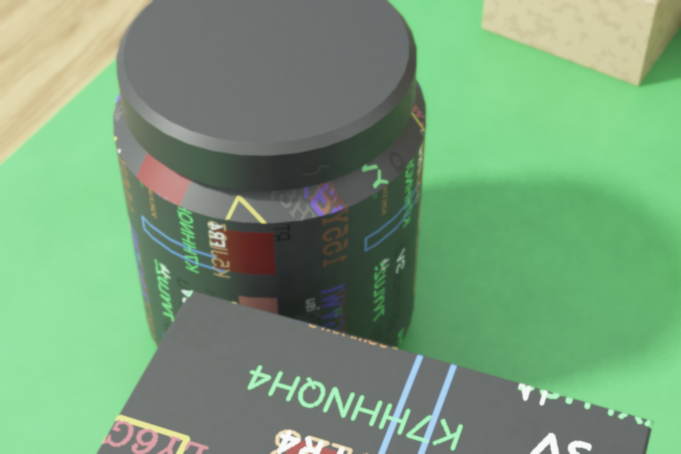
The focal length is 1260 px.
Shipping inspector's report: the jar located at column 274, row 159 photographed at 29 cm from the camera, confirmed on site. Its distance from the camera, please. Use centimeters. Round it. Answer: 29 cm
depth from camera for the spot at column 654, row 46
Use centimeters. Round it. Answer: 46 cm
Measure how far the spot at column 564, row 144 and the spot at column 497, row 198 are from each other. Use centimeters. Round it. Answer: 4 cm
